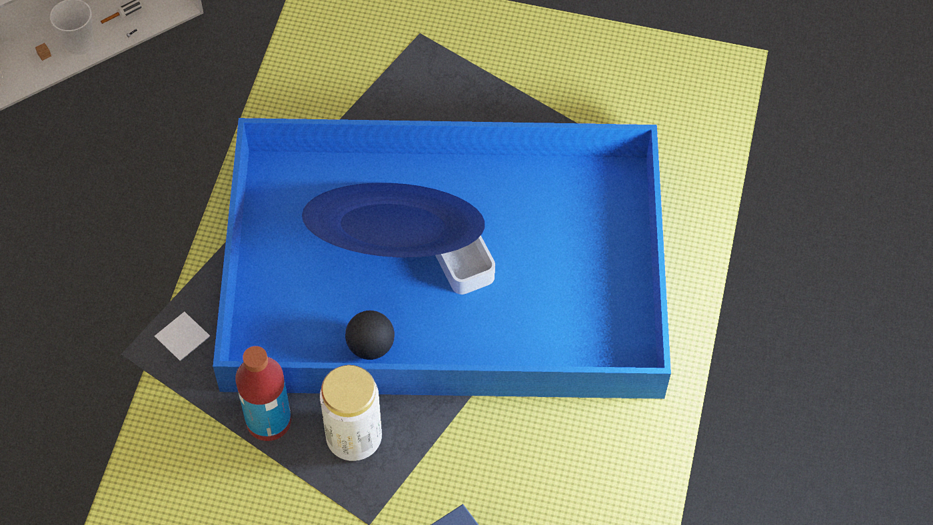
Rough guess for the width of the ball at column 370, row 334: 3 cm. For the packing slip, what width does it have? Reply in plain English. The physical width of the ball at column 370, row 334 comes out to 6 cm.
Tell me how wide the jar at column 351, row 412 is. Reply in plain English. In reality, the jar at column 351, row 412 is 7 cm wide.
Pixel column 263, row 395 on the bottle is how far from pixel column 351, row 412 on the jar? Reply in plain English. The Euclidean distance from pixel column 351, row 412 on the jar to pixel column 263, row 395 on the bottle measures 12 cm.
